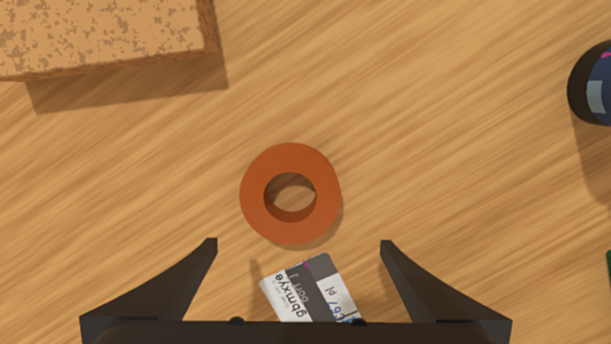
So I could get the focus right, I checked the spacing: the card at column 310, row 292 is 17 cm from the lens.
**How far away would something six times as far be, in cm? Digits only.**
102

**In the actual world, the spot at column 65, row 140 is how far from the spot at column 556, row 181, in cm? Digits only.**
23

